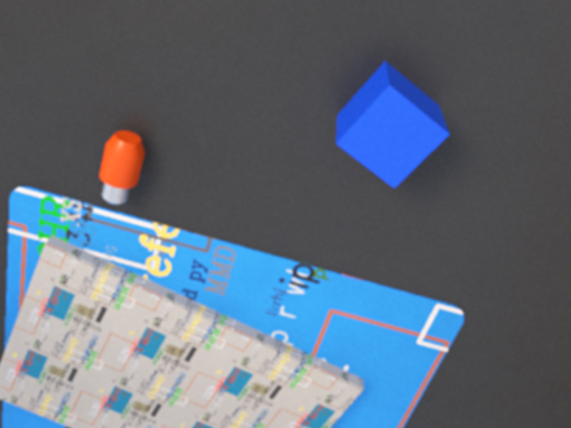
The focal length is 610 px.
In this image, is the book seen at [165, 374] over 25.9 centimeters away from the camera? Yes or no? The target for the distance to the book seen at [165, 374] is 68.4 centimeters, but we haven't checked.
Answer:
yes
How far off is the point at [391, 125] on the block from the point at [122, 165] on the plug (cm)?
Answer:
13.9 centimeters
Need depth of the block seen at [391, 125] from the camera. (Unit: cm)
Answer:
27.2 centimeters
